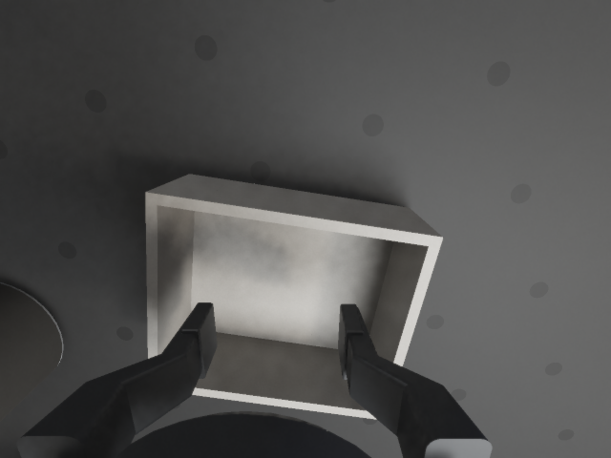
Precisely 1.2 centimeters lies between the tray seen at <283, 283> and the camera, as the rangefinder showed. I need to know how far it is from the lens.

About 15.7 centimeters, going by the photo. Is 1.2 centimeters a typo?

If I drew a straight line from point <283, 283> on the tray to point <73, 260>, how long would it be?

10.8 centimeters

